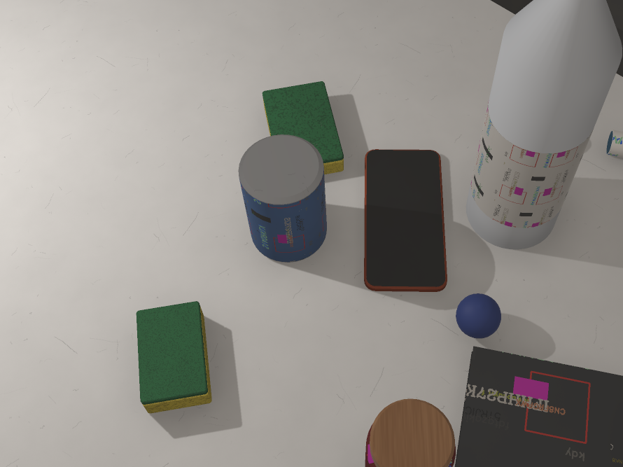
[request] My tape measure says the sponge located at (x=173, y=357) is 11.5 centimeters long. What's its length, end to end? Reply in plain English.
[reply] 11.5 centimeters.
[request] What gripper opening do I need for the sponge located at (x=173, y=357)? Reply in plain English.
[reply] 7.5 centimeters wide.
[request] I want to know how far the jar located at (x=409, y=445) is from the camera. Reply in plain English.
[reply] 68.5 centimeters.
